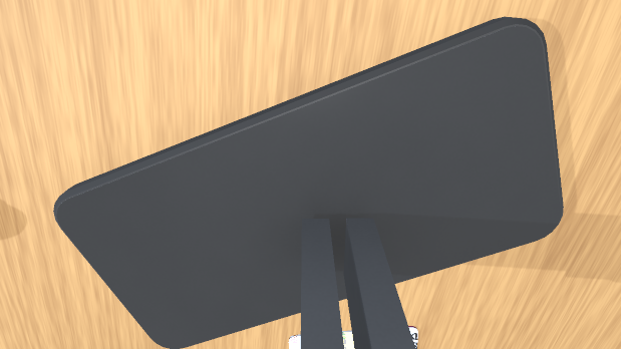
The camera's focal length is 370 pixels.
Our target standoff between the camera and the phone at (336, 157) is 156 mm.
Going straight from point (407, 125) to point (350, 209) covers 32 mm.
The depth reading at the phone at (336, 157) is 110 mm.
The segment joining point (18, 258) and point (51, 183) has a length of 37 mm.
